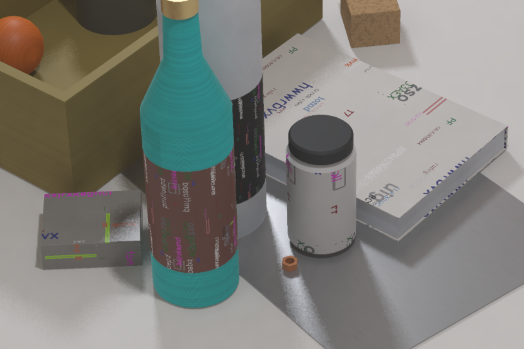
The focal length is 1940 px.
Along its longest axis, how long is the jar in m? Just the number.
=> 0.12
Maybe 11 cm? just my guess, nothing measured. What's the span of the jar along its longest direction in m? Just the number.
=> 0.12
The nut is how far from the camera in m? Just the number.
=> 1.71
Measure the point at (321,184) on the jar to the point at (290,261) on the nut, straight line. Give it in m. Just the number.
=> 0.09
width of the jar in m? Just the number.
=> 0.06
